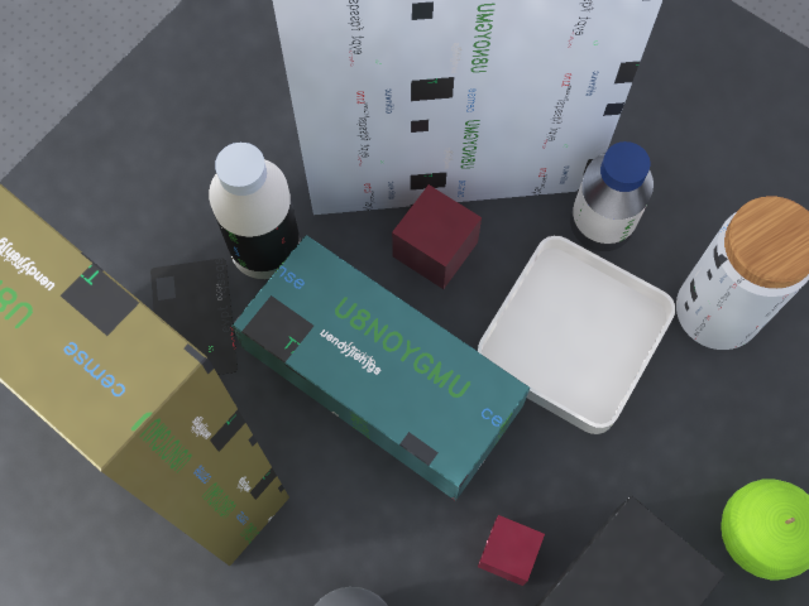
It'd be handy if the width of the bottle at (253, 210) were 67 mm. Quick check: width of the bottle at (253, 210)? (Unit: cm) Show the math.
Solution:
Depth: about 70.0 cm
Edge pixels: (219, 223), (290, 196)
Span in pixels = sqrt((290 - 219)^2 + (223 - 196)^2) = 76 px
Focal length: about 1100 px
Real span = depth * span in pixels / focal length = 70.0 * 76 / 1100 = 4.8 cm
